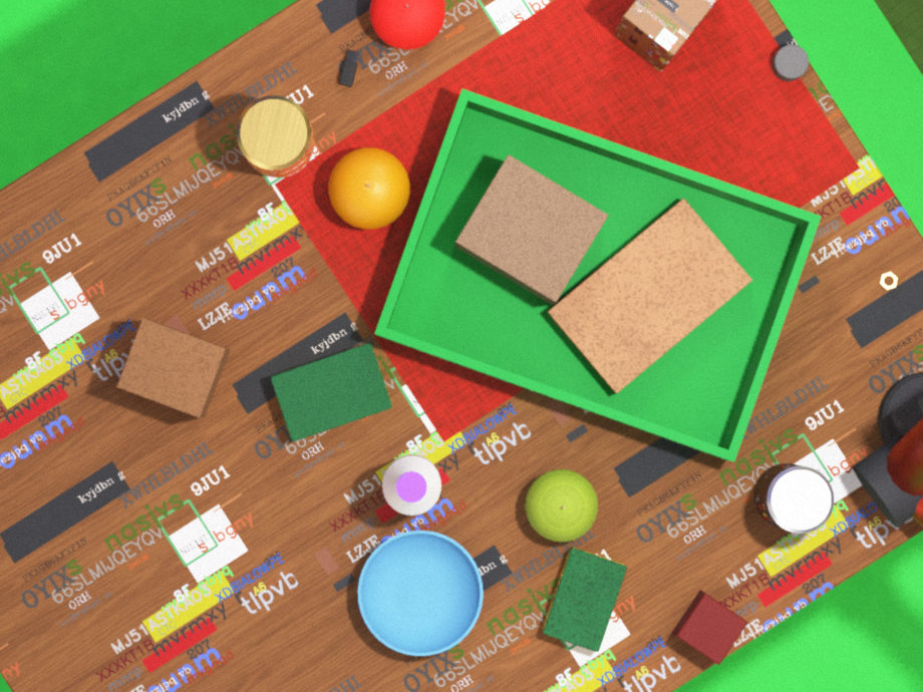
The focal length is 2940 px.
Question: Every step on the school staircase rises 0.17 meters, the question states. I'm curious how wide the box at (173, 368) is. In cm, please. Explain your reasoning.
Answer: Depth: about 292.8 cm
Endpoints: (129, 352), (216, 384)
Size in the image = sqrt((216 - 129)^2 + (384 - 352)^2) = 93 px
Actual size = depth * size in the image / focal length = 292.8 * 93 / 2940 = 9.3 cm
